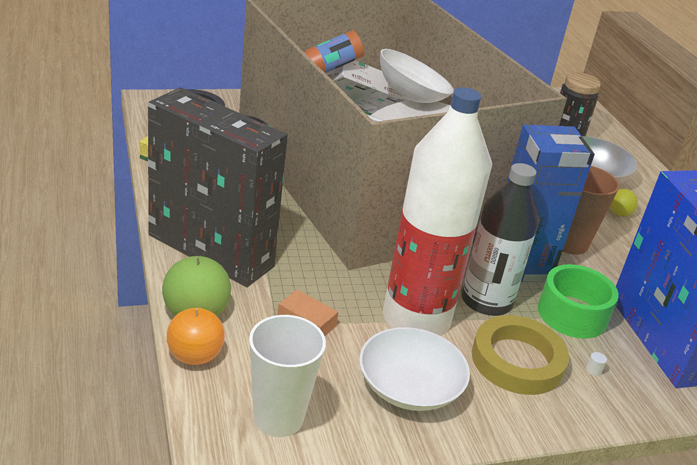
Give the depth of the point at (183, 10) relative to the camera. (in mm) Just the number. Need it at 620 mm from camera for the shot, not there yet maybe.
1588
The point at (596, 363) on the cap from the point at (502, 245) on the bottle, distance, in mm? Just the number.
180
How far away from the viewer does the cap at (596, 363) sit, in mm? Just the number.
1048
